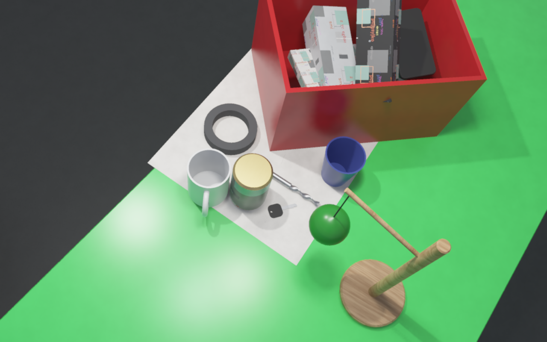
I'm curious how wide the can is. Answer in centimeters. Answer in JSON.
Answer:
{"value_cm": 7}
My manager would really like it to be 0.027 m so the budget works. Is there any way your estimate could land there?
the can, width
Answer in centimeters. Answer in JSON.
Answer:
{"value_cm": 7}
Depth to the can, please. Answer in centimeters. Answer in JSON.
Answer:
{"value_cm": 90.5}
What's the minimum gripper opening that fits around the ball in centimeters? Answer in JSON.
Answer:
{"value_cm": 6.5}
